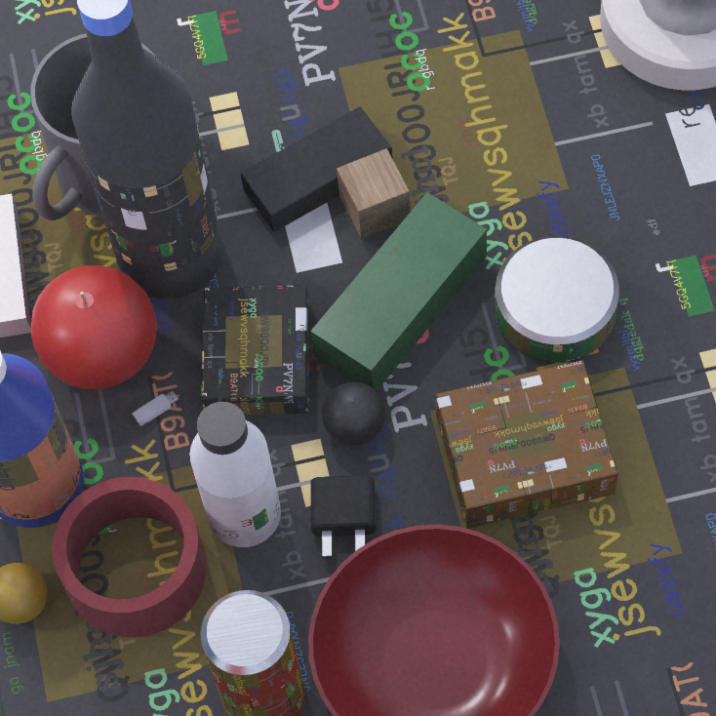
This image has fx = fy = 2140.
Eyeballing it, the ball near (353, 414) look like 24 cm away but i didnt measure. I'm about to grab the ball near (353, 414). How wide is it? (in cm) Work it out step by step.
Depth ≈ 142.8 cm
Opposite edges: (322, 414), (384, 414)
Size in the image = 384 − 322 = 62 px
Real size = depth × size in the image ÷ focal length = 142.8 × 62 ÷ 2140 = 4.1 cm
